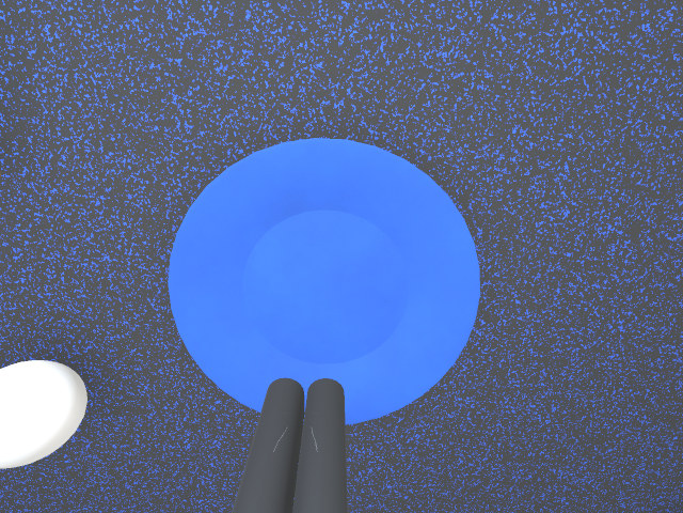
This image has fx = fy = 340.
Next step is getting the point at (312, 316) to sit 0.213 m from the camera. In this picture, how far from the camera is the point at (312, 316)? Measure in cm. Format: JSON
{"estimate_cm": 24.8}

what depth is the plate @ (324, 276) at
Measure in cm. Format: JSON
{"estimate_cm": 23.8}

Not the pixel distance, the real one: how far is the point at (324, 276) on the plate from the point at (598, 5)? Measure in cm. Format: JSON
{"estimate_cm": 22.6}

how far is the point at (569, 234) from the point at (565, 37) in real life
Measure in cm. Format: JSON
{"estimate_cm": 12}

